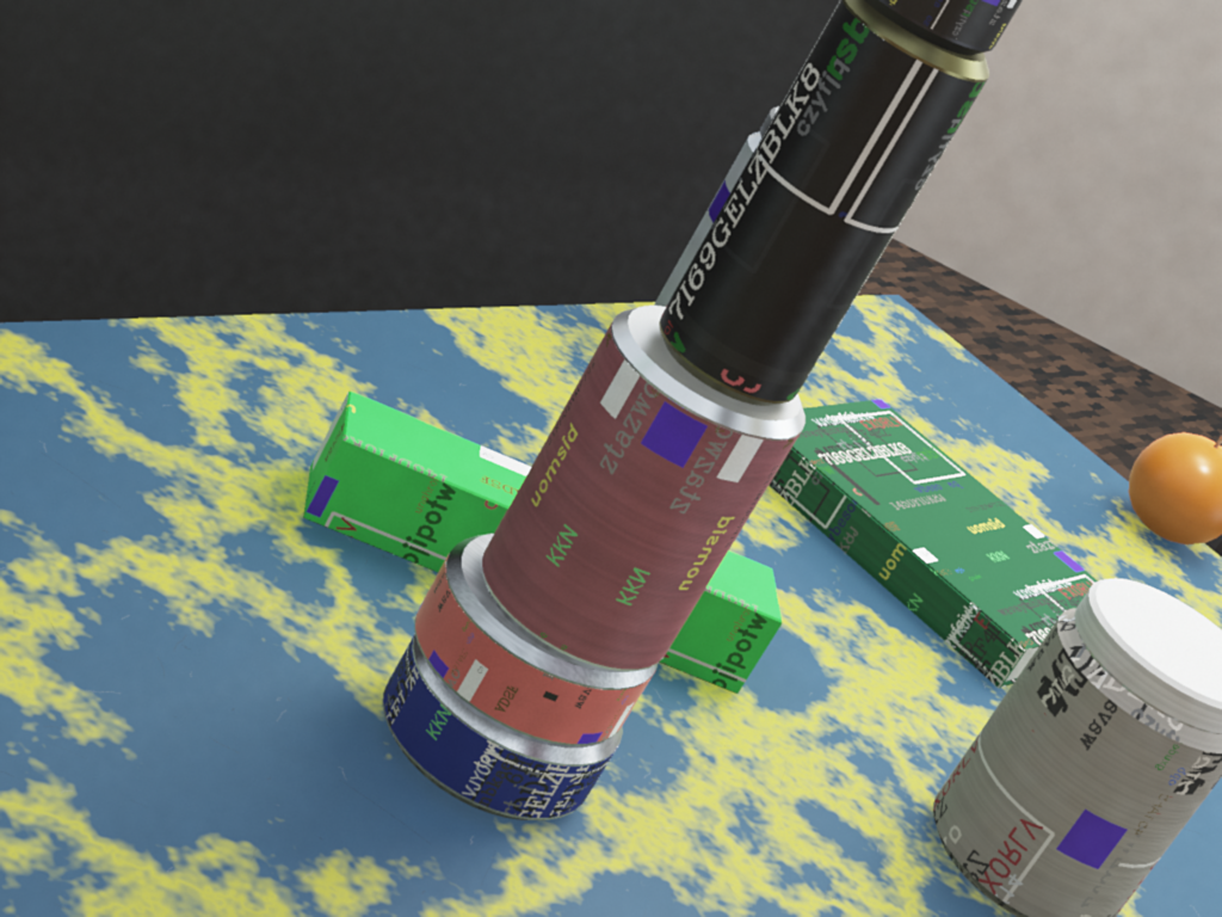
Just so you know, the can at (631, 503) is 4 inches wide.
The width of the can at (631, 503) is 4 inches.
